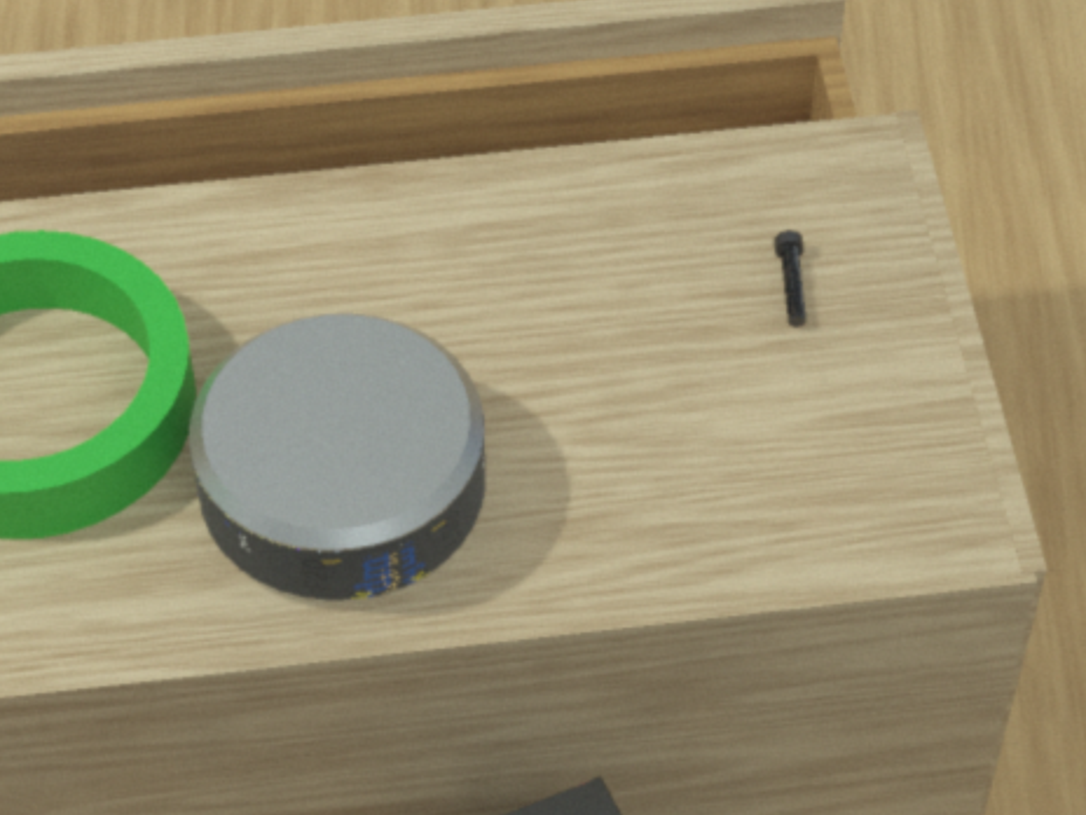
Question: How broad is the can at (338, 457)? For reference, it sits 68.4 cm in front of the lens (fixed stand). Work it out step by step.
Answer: Depth = 68.4 cm (given)
Edges: (193, 457), (483, 457)
Size in the image = 483 − 193 = 290 px
Focal length ≈ 2860 px
Actual size = depth × size in the image / focal length = 68.4 × 290 / 2860 = 6.9 cm
